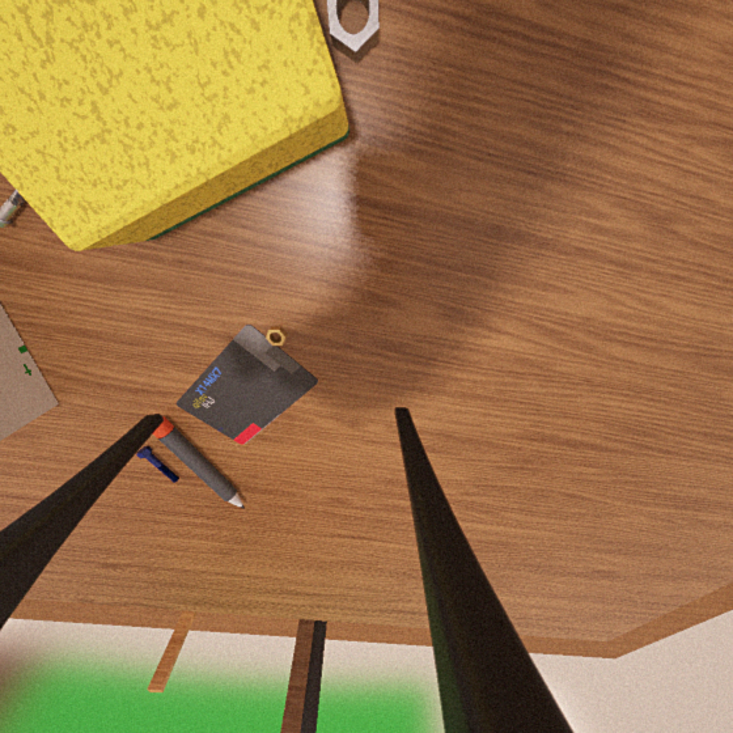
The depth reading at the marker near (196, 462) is 19 cm.
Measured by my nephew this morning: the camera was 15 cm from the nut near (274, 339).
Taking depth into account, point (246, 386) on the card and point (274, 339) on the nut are 4 cm apart.
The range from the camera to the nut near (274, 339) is 15 cm.
